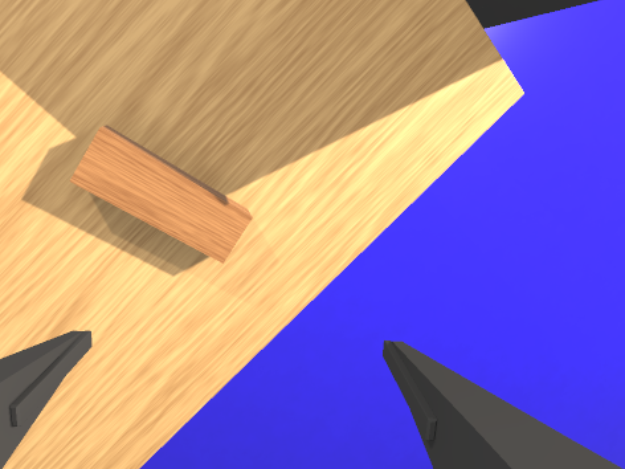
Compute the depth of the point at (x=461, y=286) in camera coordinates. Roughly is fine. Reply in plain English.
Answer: The camera is 1.44 metres from the point at (x=461, y=286).
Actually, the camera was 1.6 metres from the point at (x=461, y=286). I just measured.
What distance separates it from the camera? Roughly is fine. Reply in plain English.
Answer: It's 1.6 metres away.
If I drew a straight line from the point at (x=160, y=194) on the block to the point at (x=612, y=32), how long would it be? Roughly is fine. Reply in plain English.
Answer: I get 1.65 metres.
